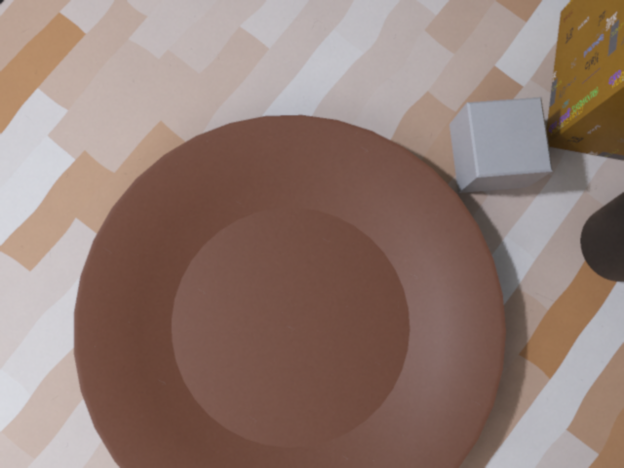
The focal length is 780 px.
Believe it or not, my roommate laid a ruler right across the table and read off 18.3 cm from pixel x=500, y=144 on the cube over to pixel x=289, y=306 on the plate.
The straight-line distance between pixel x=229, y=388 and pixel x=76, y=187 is 17.9 cm.
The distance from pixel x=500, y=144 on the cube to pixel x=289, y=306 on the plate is 18.3 cm.
